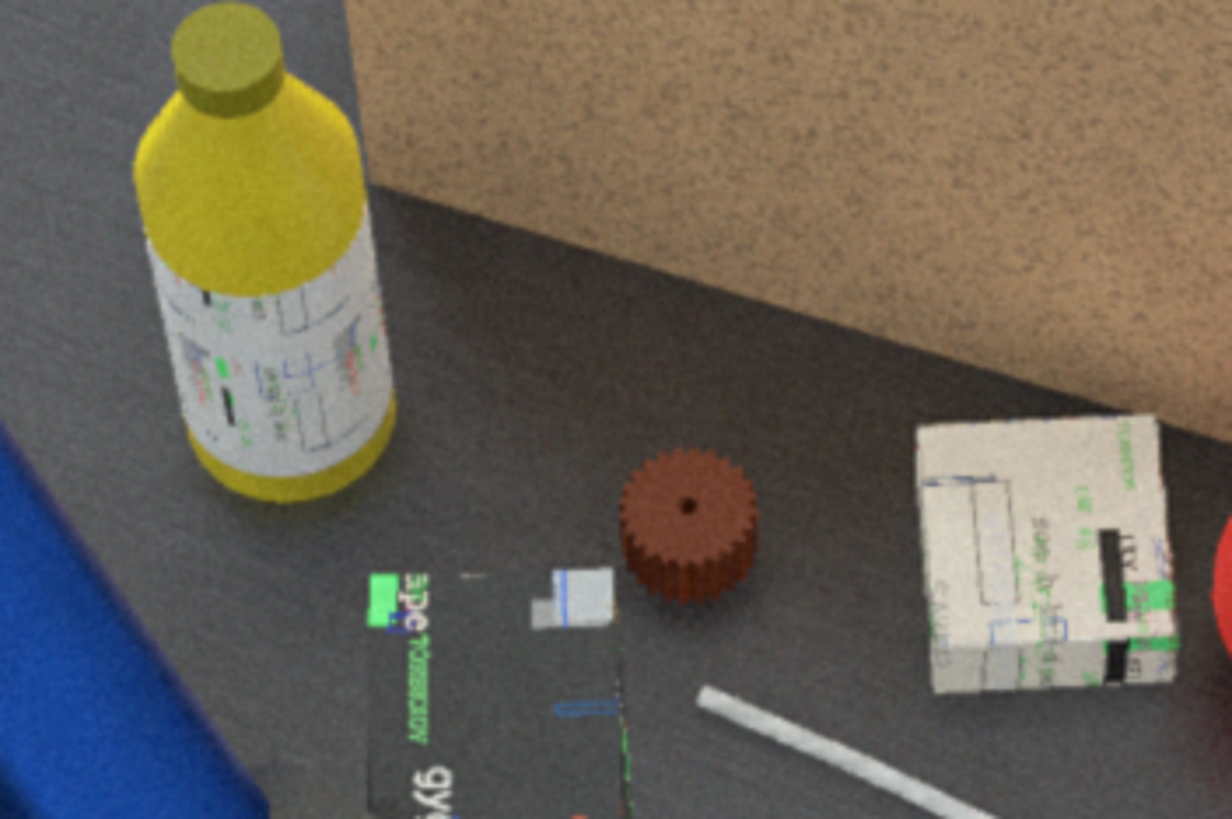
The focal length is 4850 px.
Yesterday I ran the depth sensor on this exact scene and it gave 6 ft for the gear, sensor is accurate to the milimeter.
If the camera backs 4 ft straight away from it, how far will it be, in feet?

10 ft

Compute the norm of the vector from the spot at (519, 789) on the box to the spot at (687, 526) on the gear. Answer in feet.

1 ft

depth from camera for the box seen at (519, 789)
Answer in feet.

5 ft

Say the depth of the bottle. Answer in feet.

6 ft

